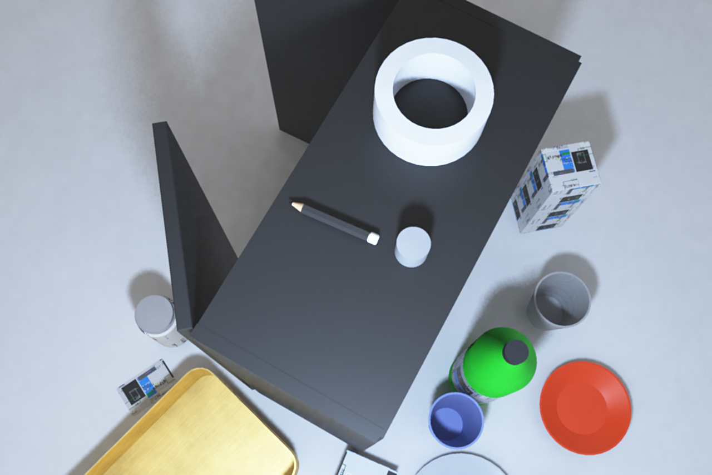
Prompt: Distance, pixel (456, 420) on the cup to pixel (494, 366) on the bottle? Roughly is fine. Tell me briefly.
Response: Straight line: 27cm.

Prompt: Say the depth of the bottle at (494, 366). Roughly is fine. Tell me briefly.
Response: Close to 99cm.

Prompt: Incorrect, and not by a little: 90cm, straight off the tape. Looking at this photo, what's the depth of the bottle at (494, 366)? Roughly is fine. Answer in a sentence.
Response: The depth is 90cm.

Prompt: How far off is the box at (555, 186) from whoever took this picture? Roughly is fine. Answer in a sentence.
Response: The depth is 102cm.

